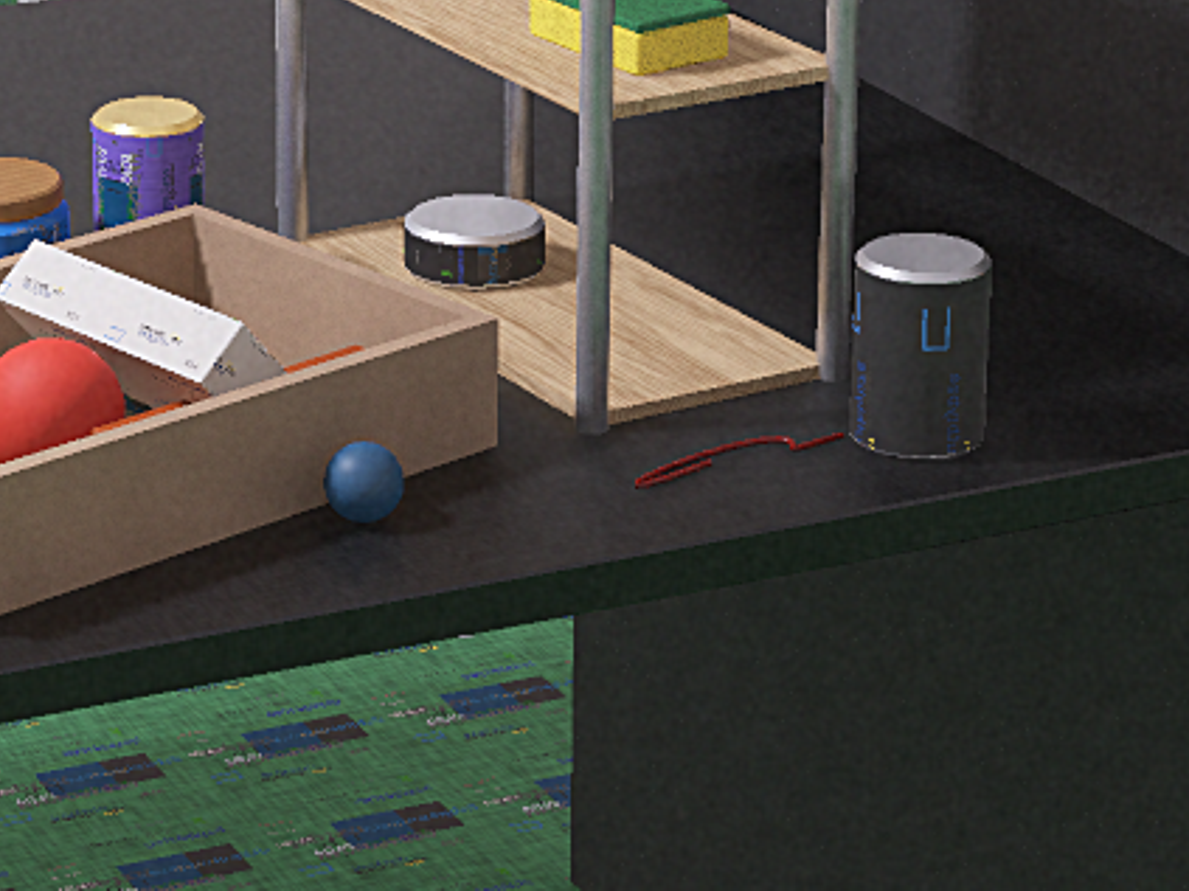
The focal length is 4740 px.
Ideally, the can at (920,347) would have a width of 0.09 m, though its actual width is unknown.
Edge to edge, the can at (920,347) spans 0.07 m.
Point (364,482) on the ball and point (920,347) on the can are 0.32 m apart.
